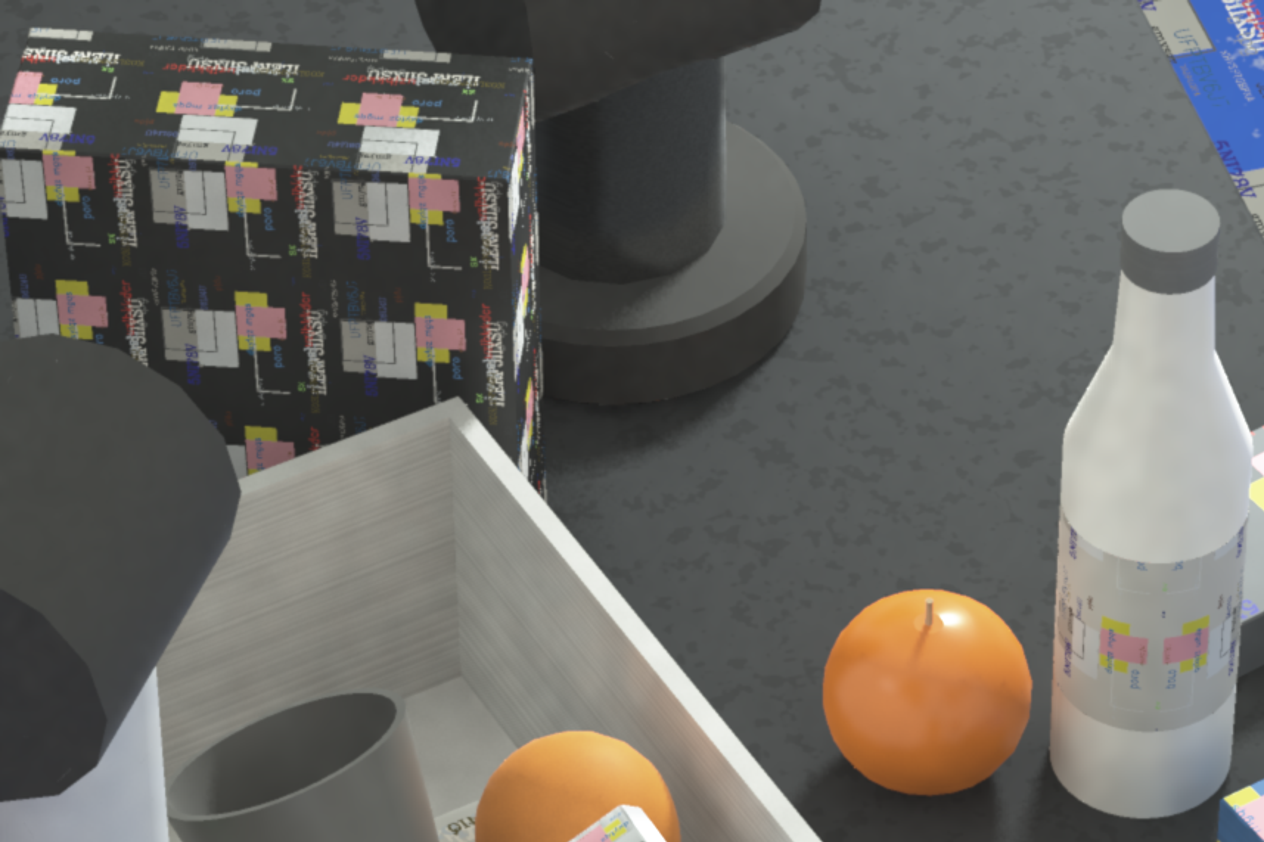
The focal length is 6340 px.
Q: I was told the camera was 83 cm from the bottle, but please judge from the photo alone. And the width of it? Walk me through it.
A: Depth: about 200.4 cm
Edge pixels: (1061, 497), (1248, 509)
Size in pixels = sqrt((1248 - 1061)^2 + (509 - 497)^2) = 187 px
Physical size = depth * size in pixels / focal length = 200.4 * 187 / 6340 = 5.9 cm
